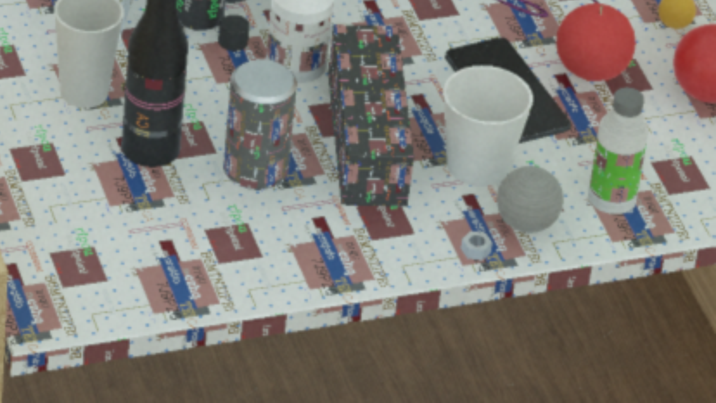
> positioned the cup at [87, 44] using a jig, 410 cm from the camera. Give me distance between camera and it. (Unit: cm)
410 cm
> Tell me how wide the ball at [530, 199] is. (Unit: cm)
About 7 cm
